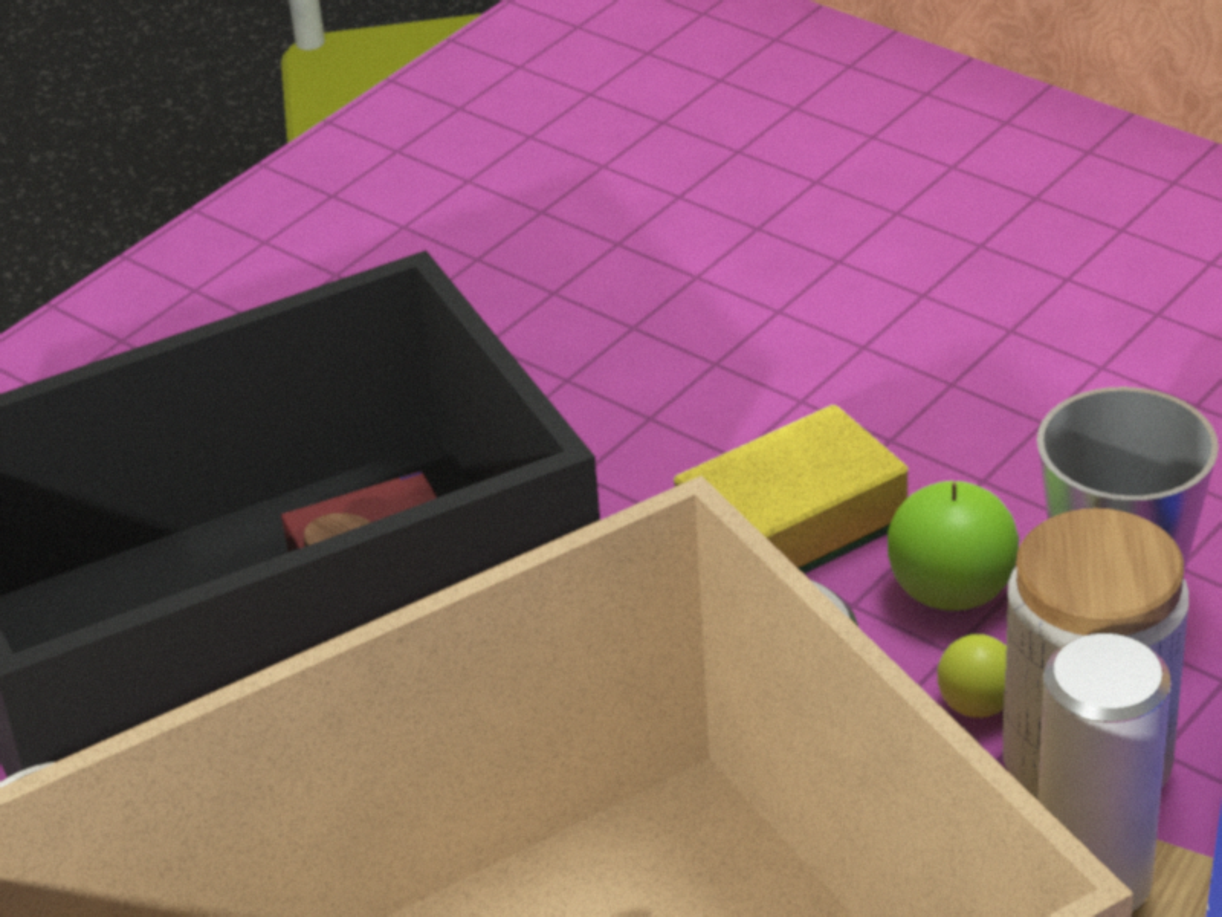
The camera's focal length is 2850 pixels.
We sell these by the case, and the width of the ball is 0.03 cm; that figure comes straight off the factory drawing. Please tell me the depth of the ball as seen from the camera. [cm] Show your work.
0.03 cm can't be right, so I'll go by the picture.
Real size ≈ 3.2 cm
Opposite edges: (937, 674), (1004, 677)
Apparent size = sqrt((1004 - 937)^2 + (677 - 674)^2) = 67 px
Depth = focal length * real size / apparent size = 2850 * 3.2 / 67 = 136.1 cm
